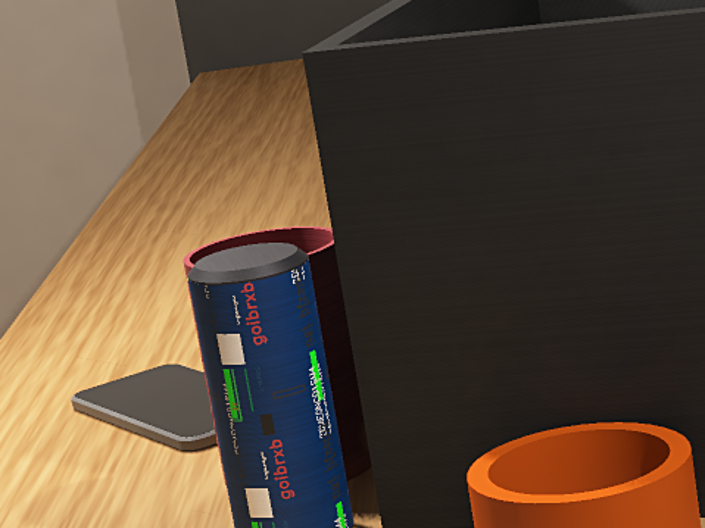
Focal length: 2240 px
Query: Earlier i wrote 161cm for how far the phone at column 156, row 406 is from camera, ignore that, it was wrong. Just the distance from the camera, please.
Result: approximately 123cm
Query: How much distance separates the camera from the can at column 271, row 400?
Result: approximately 98cm
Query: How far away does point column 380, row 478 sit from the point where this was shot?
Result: approximately 100cm
